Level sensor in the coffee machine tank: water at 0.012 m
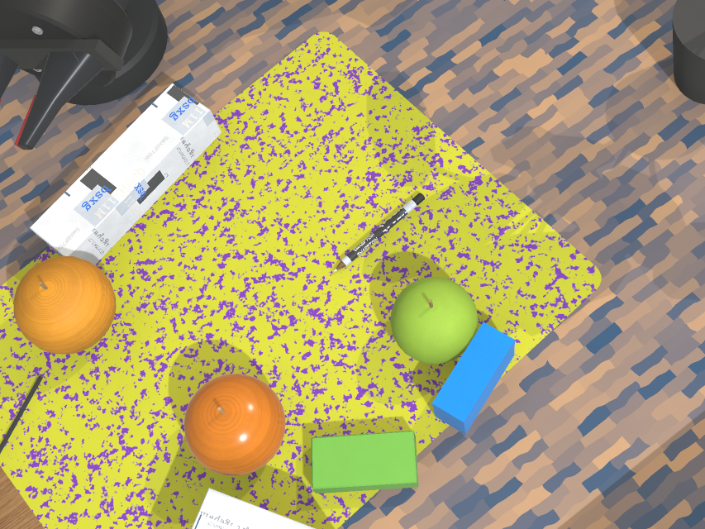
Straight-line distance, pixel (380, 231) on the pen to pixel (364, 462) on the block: 0.19 m.
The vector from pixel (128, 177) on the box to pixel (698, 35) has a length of 0.47 m.
